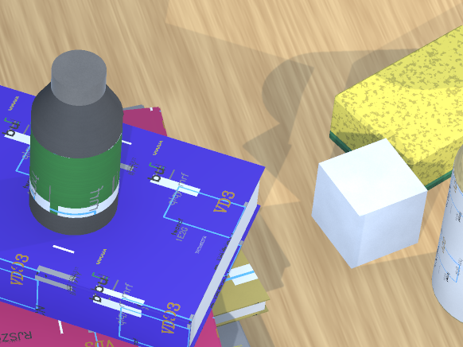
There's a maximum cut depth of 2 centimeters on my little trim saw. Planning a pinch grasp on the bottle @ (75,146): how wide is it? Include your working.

Distance ≈ 153.3 cm
Opposite edges: (30, 140), (121, 144)
Apparent size = √((121 - 30)² + (144 - 140)²) = 91 px
Focal length ≈ 2770 px
Real size = distance × apparent size / focal length = 153.3 × 91 / 2770 = 5.0 cm
